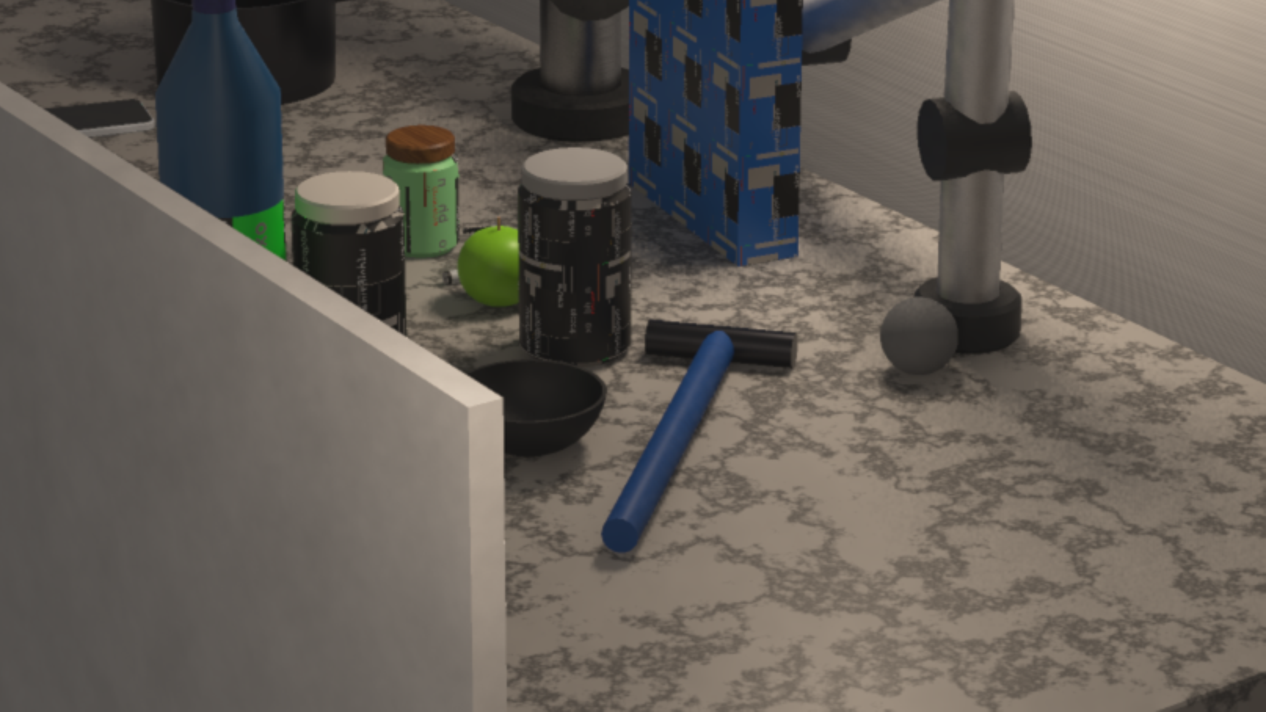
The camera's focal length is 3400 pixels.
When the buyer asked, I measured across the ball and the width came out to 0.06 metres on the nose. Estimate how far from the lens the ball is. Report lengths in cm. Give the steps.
True span = 6.0 cm (given)
Opposite edges: (880, 336), (957, 336)
Span in pixels = 957 - 880 = 77 px
Distance from the camera = focal length * true span / span in pixels = 3400 * 6.0 / 77 = 264.9 cm
